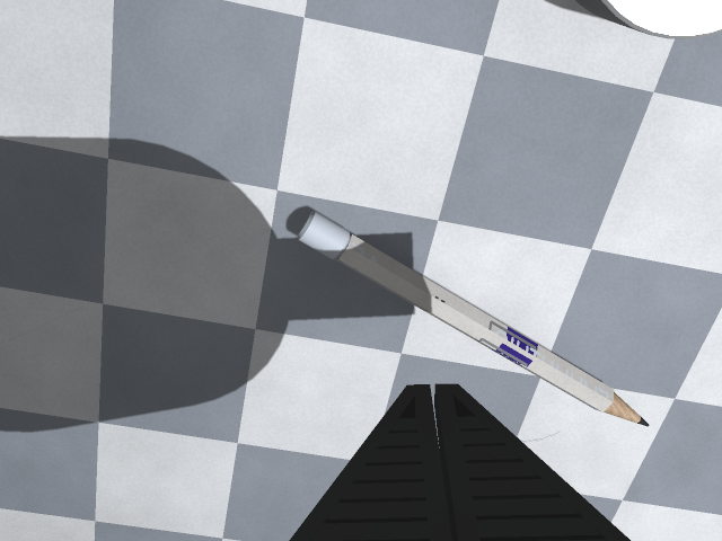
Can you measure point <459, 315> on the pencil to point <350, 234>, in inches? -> 1.5
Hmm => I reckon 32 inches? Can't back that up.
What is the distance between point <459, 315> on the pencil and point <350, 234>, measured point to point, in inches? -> 1.5
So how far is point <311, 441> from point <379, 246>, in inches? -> 2.9
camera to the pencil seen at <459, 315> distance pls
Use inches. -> 7.5
